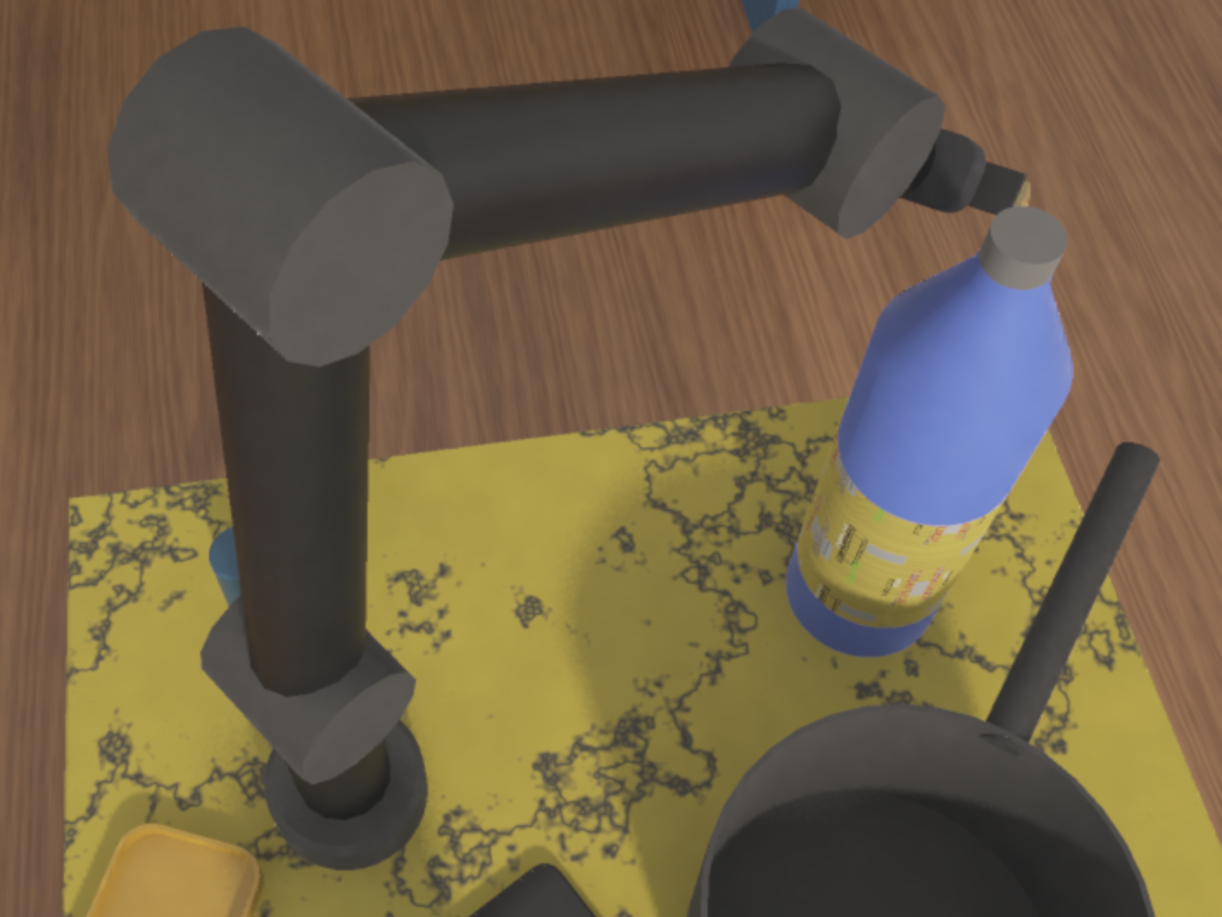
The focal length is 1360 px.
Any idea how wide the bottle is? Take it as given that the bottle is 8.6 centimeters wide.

8.6 centimeters.

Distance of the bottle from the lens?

59.2 centimeters.

